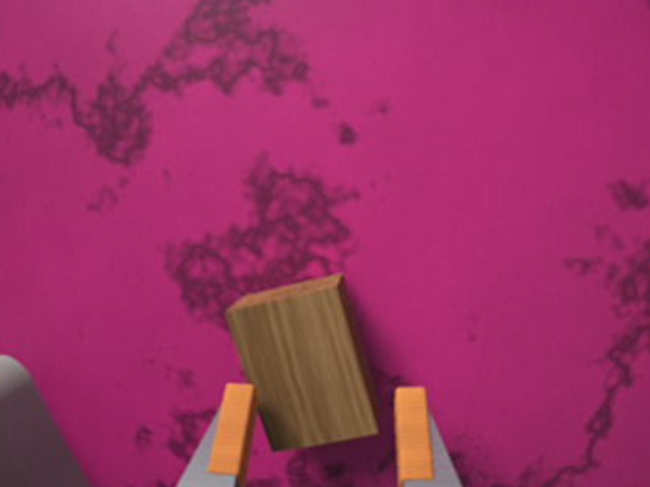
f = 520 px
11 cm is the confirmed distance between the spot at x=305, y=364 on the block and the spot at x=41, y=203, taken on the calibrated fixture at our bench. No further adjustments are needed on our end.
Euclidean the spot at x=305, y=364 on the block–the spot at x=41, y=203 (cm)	11
